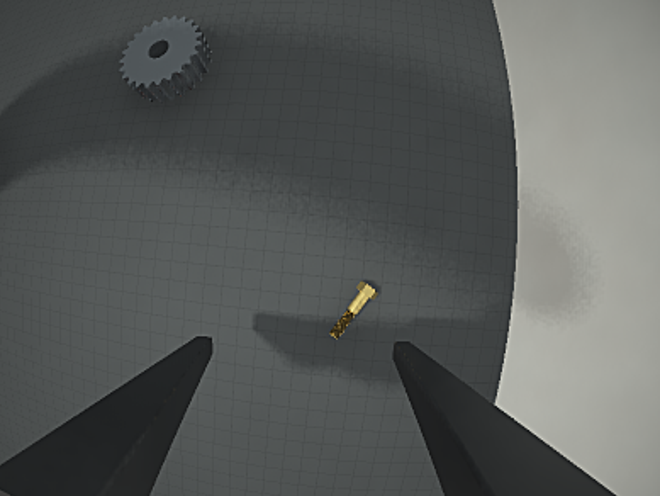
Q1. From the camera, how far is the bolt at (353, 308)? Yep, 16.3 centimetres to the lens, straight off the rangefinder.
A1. 16.3 centimetres

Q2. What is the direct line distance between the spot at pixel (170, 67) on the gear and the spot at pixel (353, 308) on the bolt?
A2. 16.3 centimetres

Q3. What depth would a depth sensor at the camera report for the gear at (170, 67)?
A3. 15.6 centimetres

